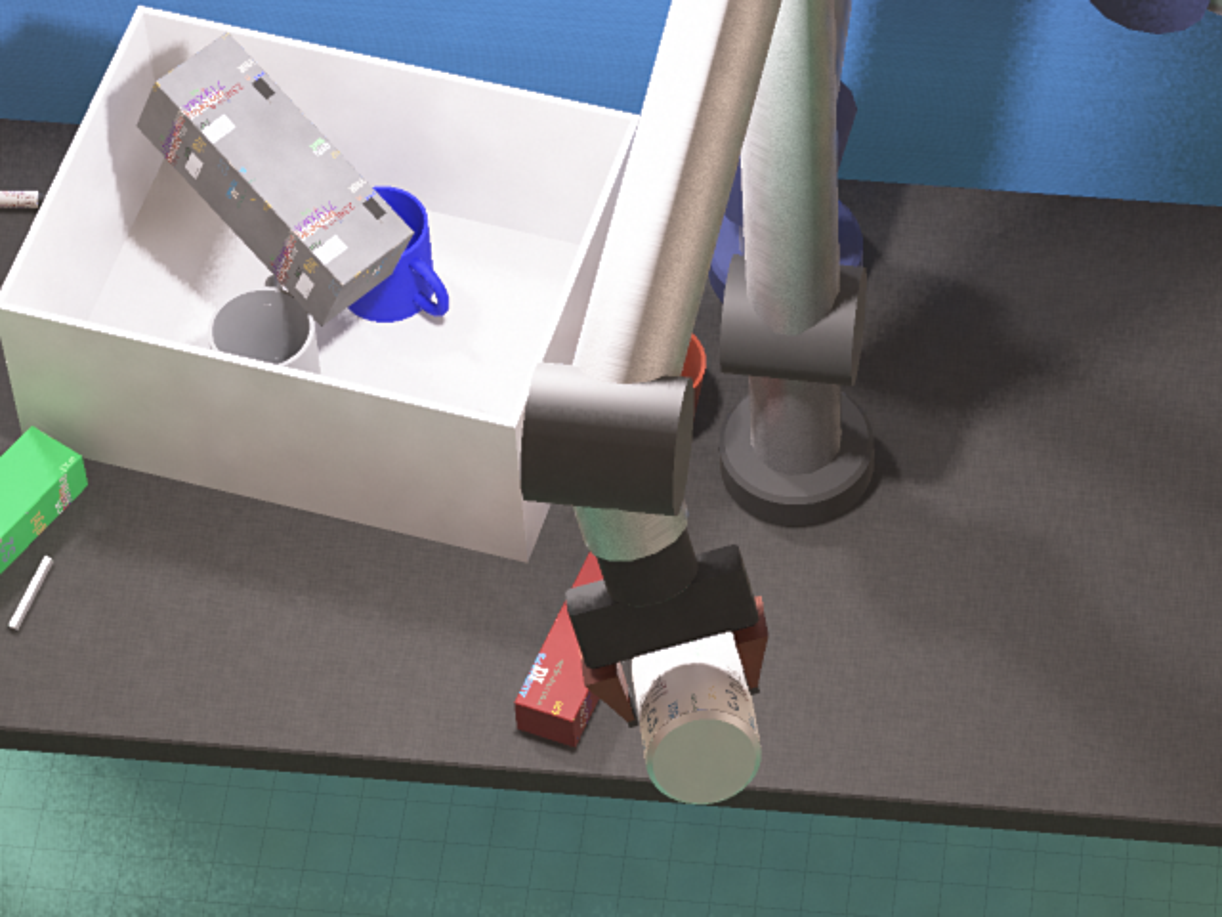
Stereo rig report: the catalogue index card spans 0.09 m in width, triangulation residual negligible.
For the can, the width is 0.07 m.
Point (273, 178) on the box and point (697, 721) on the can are 0.72 m apart.
